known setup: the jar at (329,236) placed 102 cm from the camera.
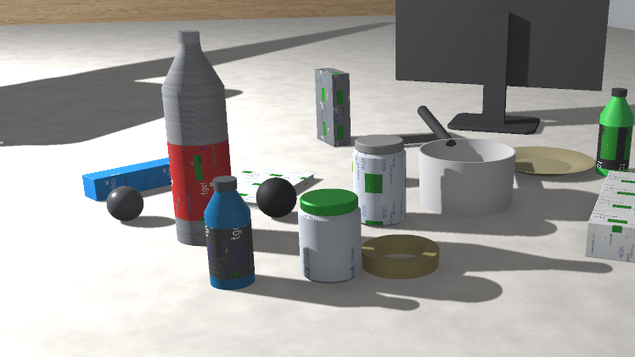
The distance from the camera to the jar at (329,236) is 102 cm.
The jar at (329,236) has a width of 8 cm.
